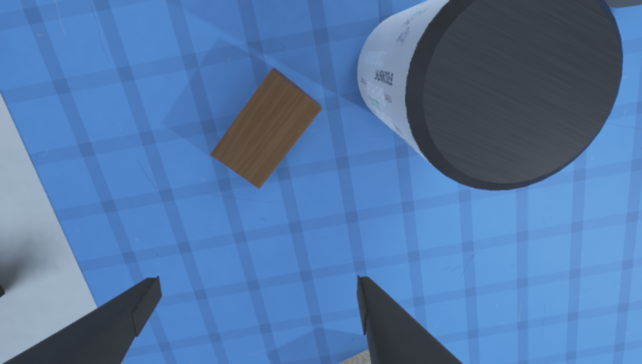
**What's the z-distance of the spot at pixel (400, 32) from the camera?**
5.5 inches

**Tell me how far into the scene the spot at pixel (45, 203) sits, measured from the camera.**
44.2 inches

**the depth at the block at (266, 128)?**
8.3 inches

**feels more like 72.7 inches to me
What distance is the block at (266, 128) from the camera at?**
8.3 inches

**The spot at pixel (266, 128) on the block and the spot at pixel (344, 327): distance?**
6.5 inches

